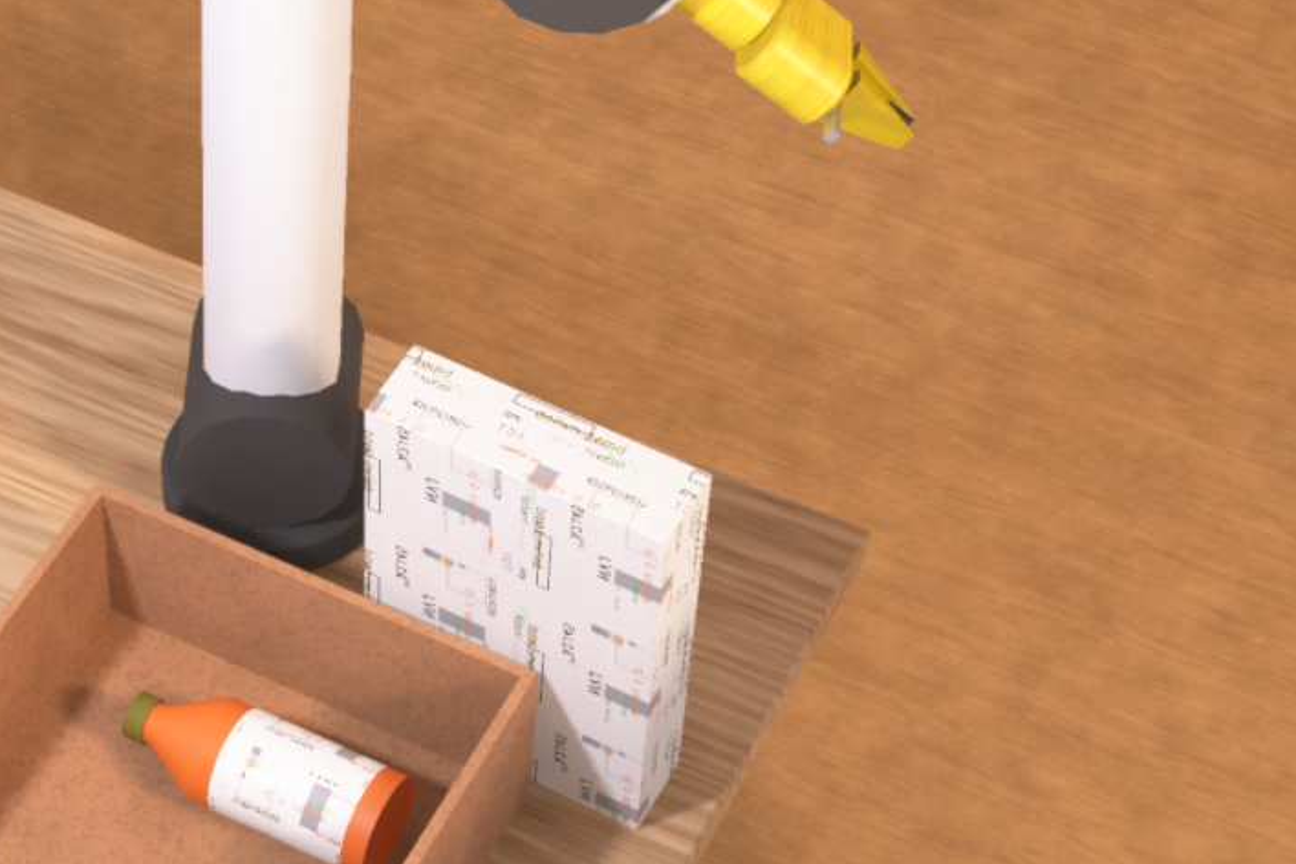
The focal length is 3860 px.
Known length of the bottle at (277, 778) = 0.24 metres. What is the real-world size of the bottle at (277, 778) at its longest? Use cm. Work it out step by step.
Physical size ≈ 24.0 cm (as stated)
Answer: 24.0 cm
